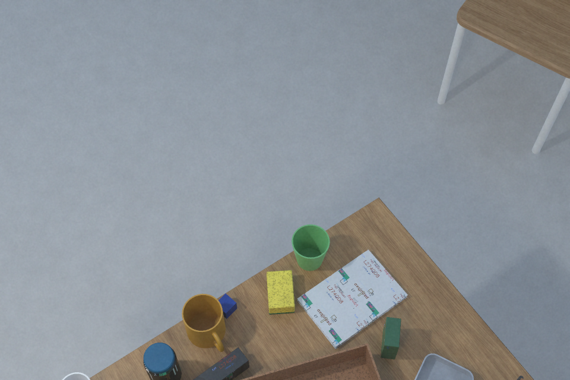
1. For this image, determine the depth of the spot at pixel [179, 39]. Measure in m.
about 3.22 m
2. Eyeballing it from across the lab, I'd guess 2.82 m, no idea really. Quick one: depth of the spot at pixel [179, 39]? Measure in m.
about 3.22 m
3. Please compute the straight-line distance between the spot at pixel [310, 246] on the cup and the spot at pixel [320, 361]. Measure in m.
about 0.3 m
